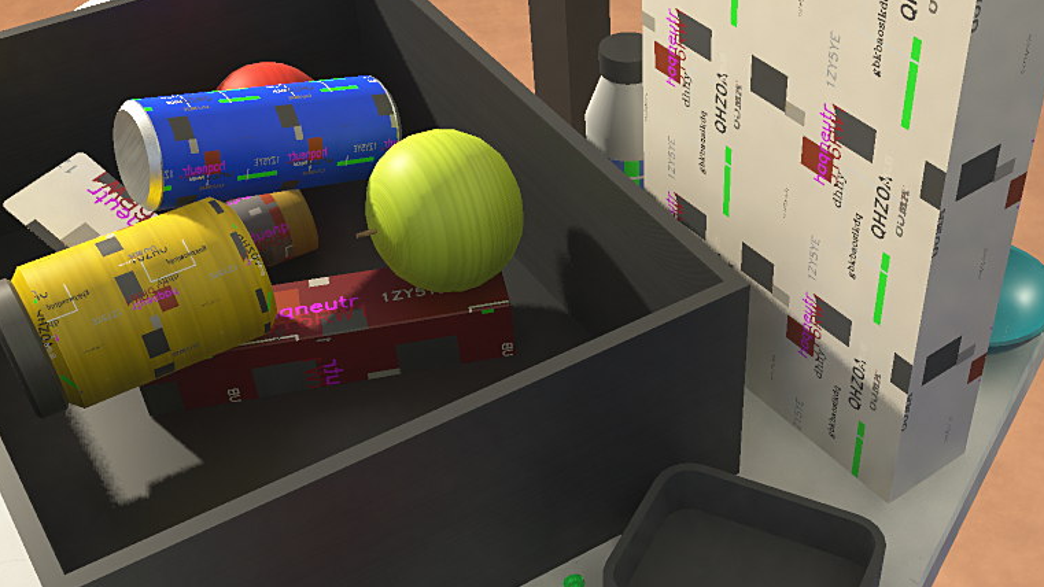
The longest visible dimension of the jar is 11.6 centimetres.
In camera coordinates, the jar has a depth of 61.9 centimetres.
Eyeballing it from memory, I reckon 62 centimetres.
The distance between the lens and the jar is 61.9 centimetres.
